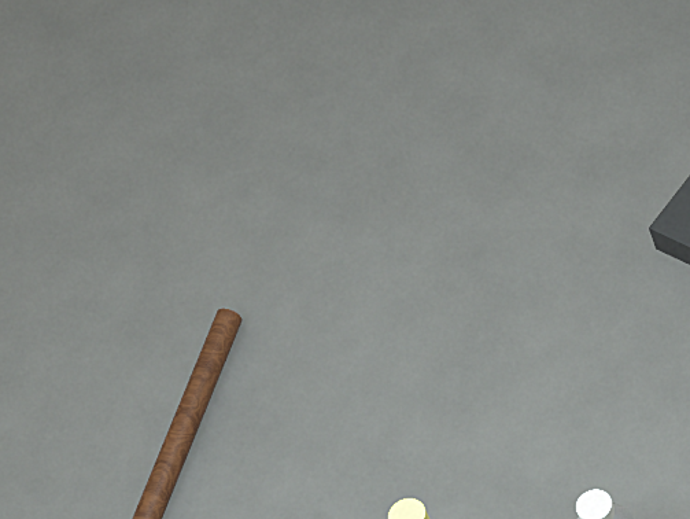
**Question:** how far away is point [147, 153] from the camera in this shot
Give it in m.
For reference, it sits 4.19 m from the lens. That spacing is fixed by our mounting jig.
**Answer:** 4.19 m

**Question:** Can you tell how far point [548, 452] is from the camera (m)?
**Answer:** 3.79 m

